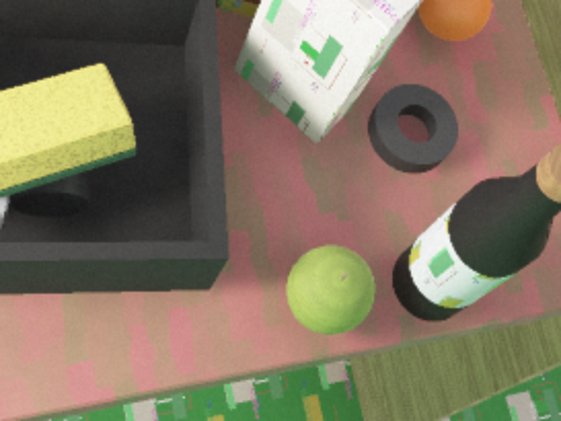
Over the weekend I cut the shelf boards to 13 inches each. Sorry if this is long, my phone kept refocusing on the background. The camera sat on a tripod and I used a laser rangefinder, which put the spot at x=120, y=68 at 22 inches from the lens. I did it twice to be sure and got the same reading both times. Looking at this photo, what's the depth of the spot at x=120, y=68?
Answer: 22 inches
